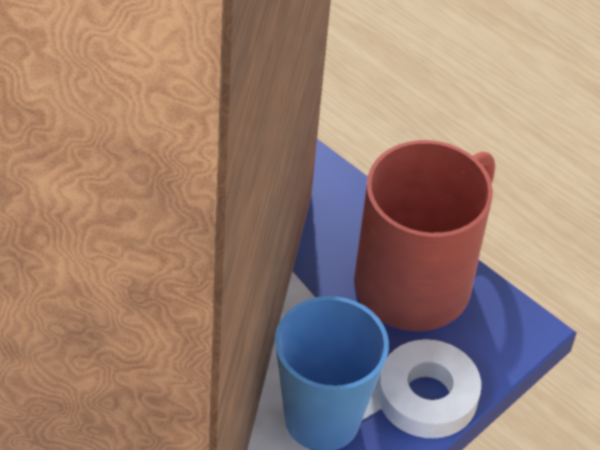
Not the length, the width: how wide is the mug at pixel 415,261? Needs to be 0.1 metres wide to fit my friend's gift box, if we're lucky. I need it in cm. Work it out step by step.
Distance from the camera ≈ 122.8 cm
Edges: (361, 225), (481, 245)
Span in the image = sqrt((481 - 361)^2 + (245 - 225)^2) = 122 px
Focal length ≈ 1760 px
Actual span = distance from the camera * span in the image / focal length = 122.8 * 122 / 1760 = 8.5 cm
